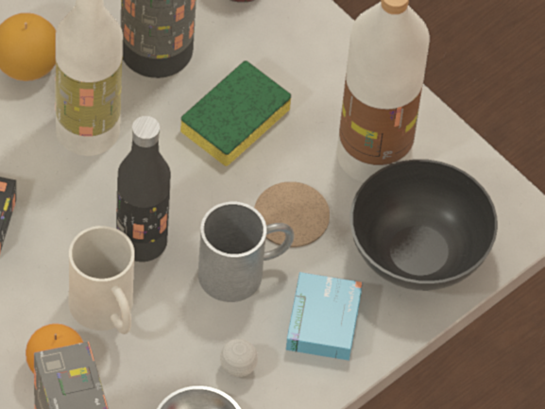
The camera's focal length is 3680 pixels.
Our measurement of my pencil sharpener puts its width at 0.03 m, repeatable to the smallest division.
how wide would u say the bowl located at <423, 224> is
0.16 m
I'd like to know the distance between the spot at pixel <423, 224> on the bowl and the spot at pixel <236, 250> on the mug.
0.22 m
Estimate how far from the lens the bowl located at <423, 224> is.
4.26 m
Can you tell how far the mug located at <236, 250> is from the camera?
4.24 m
